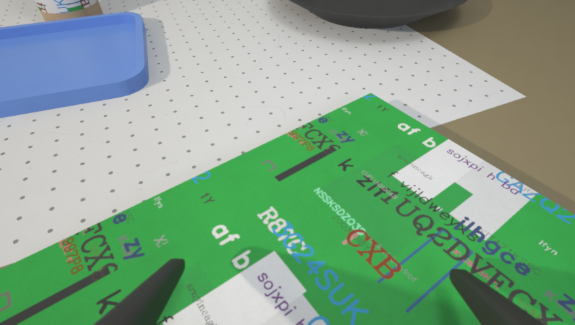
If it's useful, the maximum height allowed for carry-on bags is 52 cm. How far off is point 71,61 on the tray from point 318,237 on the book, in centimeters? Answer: As the crow flies, point 318,237 on the book to point 71,61 on the tray is 24.6 cm.
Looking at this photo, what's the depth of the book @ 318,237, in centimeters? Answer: Measured from the camera, the book @ 318,237 is 13.4 cm away.
